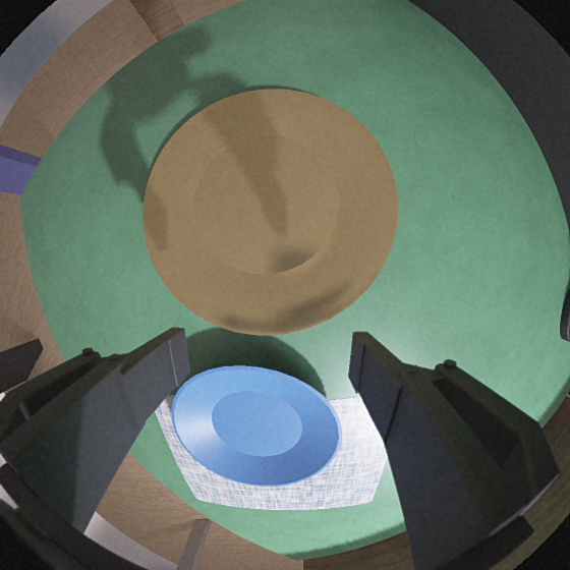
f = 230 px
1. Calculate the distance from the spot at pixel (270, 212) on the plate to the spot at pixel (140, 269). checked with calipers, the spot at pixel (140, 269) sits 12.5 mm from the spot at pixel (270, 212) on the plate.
It looks closer to 12.5 centimetres, so I'd double-check that 12.5 mm.
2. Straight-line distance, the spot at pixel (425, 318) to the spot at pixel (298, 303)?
11.3 centimetres
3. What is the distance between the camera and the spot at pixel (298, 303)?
15.9 centimetres
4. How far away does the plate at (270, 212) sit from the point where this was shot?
16.1 centimetres
